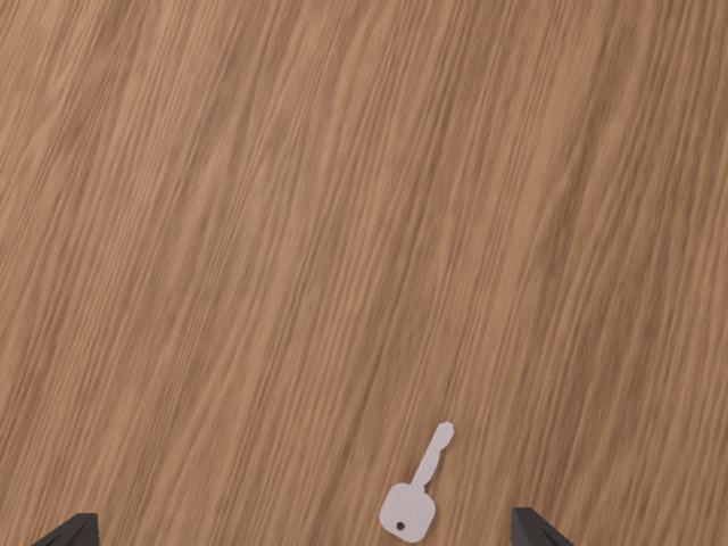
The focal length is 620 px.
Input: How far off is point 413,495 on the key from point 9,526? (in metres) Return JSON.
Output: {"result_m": 0.2}
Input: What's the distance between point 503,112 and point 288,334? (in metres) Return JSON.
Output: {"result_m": 0.16}
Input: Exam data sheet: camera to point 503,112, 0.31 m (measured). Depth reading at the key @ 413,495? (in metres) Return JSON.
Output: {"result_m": 0.28}
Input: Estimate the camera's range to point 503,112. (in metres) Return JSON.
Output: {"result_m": 0.31}
